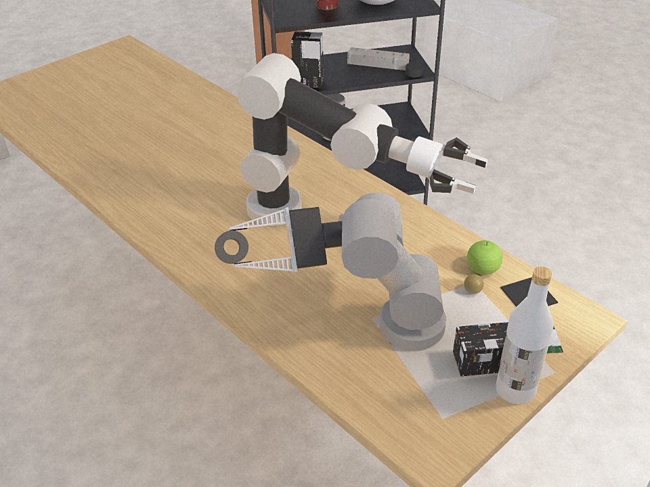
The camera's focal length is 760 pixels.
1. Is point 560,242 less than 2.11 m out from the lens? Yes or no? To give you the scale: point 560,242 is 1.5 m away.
Yes.
